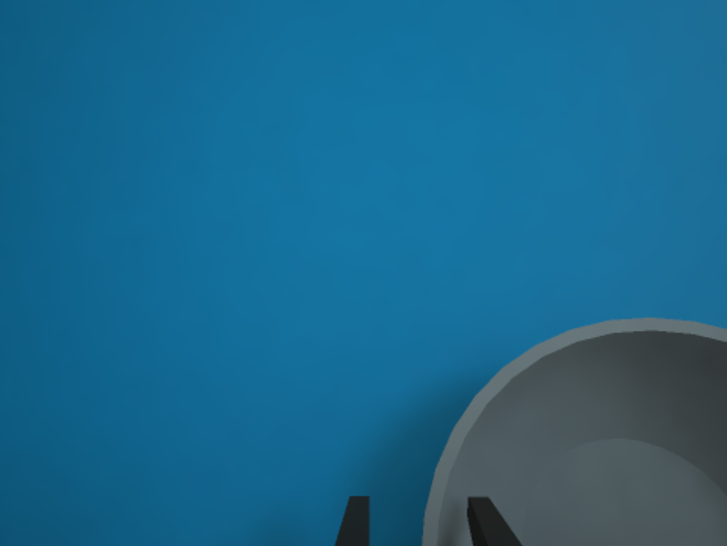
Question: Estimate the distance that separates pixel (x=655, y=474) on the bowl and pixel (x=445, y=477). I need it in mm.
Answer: about 63 mm

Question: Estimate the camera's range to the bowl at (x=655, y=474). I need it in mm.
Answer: about 129 mm

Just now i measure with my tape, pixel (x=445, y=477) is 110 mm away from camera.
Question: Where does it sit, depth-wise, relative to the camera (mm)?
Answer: 110 mm

